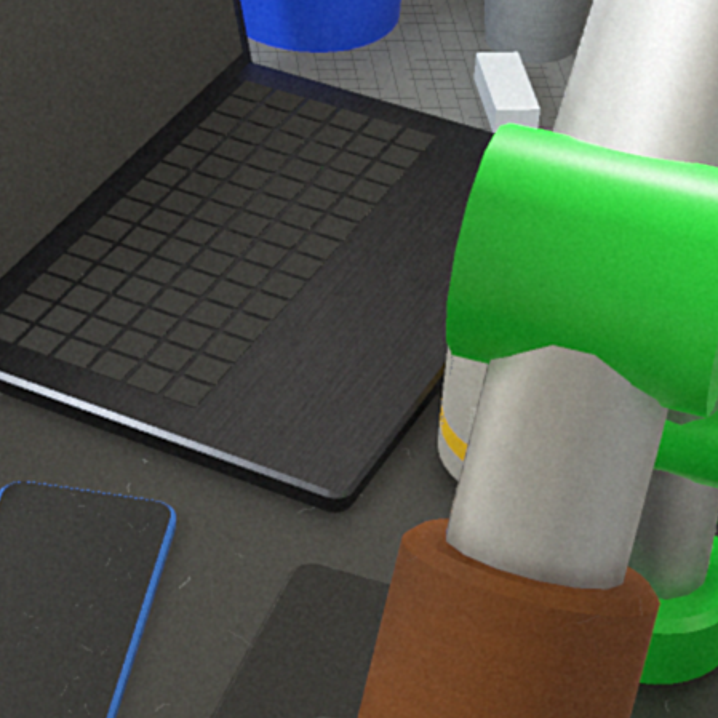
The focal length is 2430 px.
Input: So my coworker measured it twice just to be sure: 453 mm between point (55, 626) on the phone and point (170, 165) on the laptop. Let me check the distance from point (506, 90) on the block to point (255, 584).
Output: It comes to 537 mm.
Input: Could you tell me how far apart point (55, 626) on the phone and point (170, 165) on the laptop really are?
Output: It comes to 453 mm.
